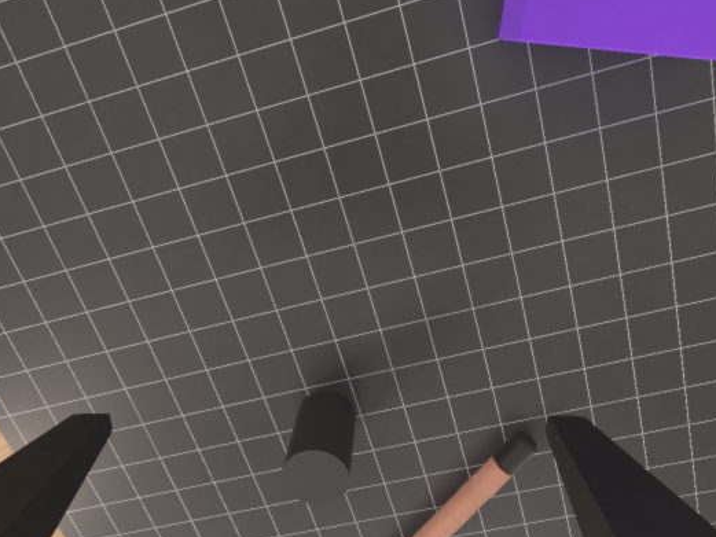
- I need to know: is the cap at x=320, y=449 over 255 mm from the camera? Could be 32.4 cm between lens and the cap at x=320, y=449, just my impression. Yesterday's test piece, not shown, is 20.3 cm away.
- No
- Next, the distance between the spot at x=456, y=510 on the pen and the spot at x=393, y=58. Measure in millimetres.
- Around 140 mm
